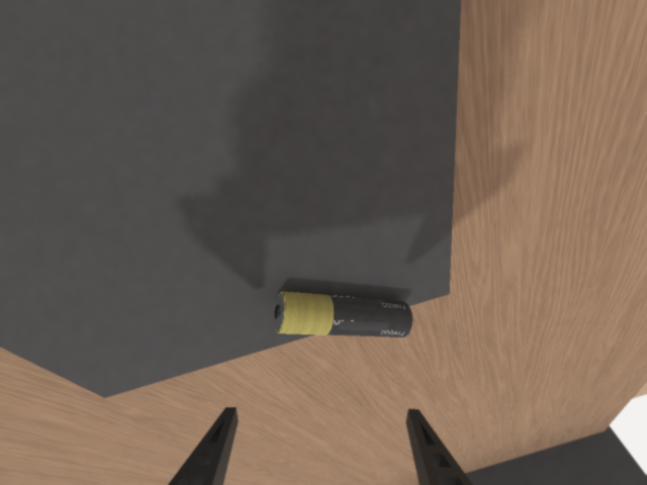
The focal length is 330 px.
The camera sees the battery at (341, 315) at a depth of 0.146 m.
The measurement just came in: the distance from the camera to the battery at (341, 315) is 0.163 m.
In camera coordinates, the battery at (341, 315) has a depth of 0.163 m.
